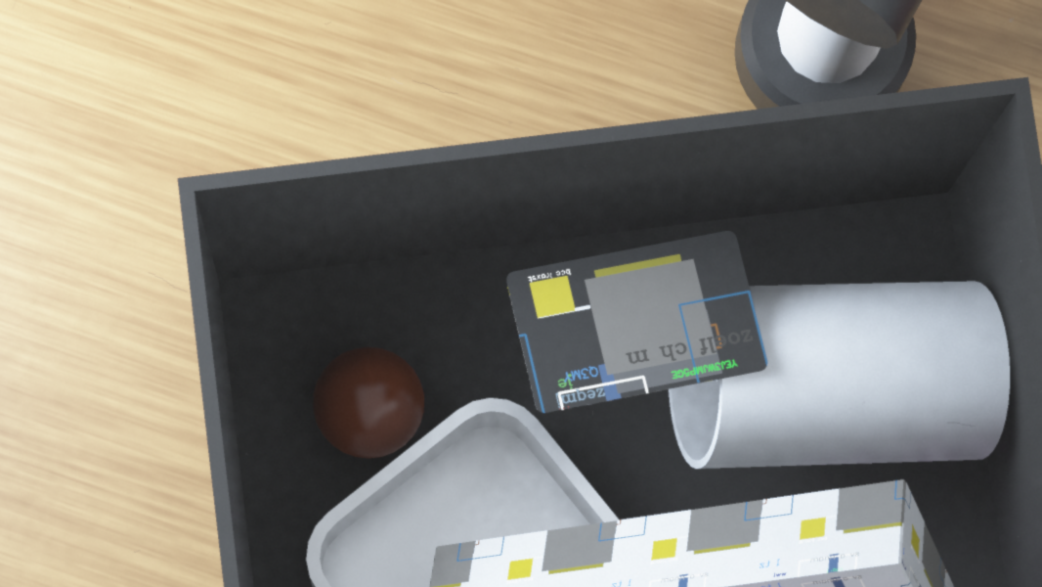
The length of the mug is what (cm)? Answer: around 11 cm
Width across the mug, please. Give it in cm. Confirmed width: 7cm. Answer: 7 cm
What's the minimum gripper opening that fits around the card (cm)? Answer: around 6 cm
